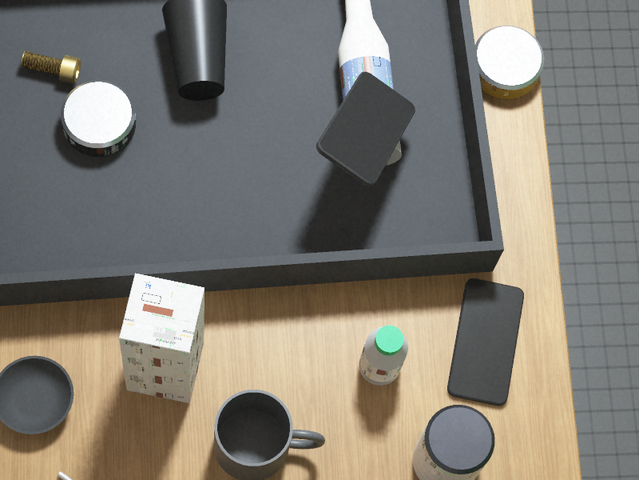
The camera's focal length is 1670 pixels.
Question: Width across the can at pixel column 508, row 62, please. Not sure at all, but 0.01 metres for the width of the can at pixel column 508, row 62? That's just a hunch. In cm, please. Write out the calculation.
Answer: Distance from the camera: about 197.6 cm
Edge pixels: (479, 66), (543, 56)
Size in pixels = sqrt((543 - 479)^2 + (66 - 56)^2) = 65 px
Actual size = distance from the camera * size in pixels / focal length = 197.6 * 65 / 1670 = 7.7 cm
